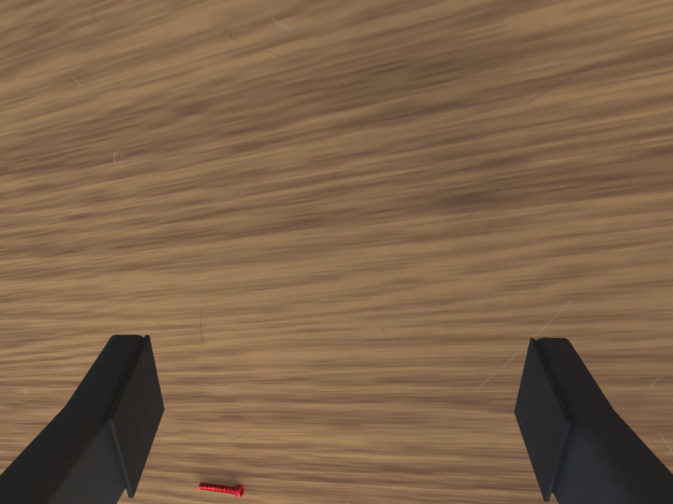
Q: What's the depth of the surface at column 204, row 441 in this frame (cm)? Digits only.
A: 23.9
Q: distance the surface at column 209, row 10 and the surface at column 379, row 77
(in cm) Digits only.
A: 4.6
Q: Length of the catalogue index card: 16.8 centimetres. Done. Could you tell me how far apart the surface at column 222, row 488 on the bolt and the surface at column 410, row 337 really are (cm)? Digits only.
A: 12.1
